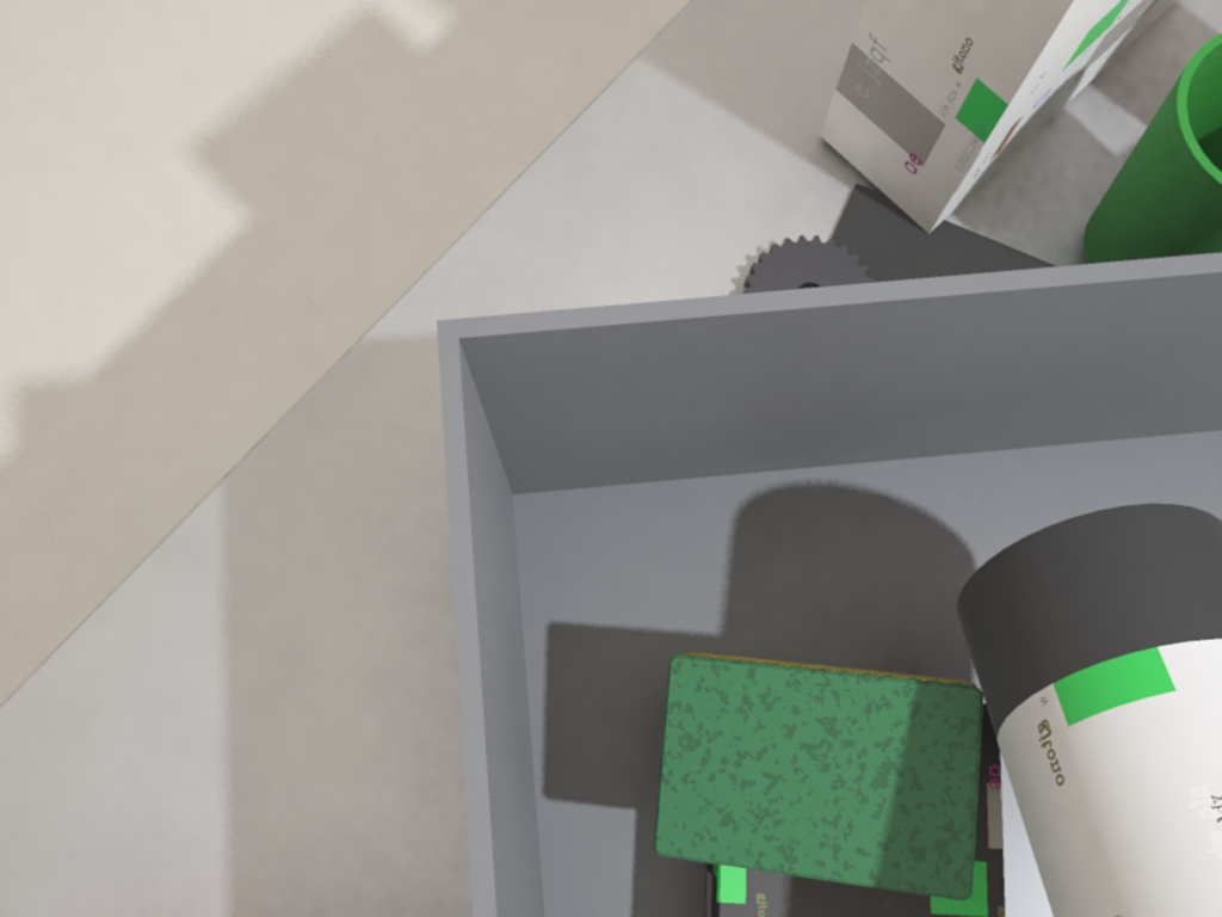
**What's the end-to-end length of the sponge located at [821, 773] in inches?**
3.5 in

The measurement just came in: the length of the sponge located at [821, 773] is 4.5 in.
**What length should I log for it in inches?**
4.5 in

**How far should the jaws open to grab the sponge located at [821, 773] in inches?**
3 in

